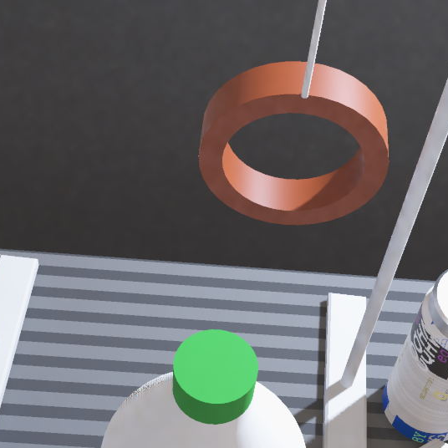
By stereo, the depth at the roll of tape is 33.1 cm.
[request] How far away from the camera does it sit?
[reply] 33.1 cm
